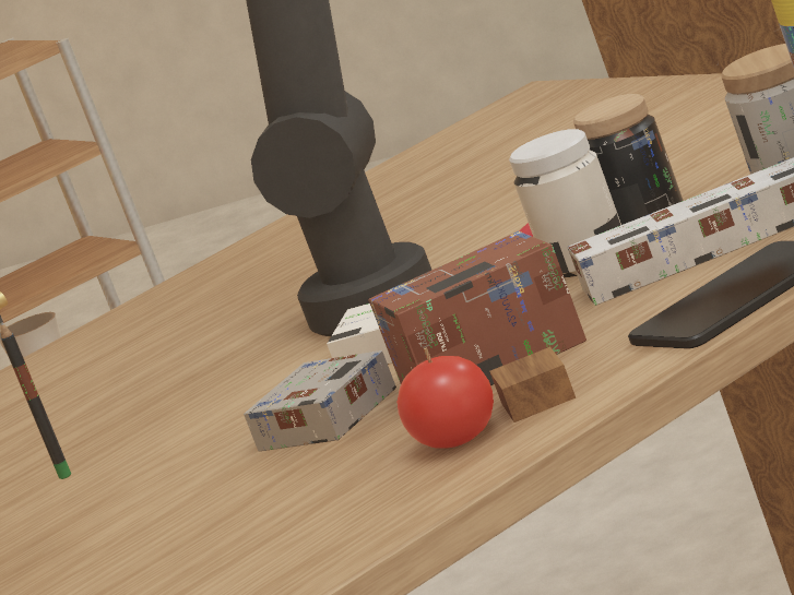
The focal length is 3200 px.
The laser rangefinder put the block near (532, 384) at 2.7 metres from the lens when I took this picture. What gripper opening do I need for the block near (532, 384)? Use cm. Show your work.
Distance from the camera = 270.0 cm (as stated)
Endpoints: (499, 397), (565, 371)
Apparent size = √((565 − 499)² + (397 − 371)²) = 71 px
True size = distance from the camera × apparent size / focal length = 270.0 × 71 / 3200 = 6.0 cm
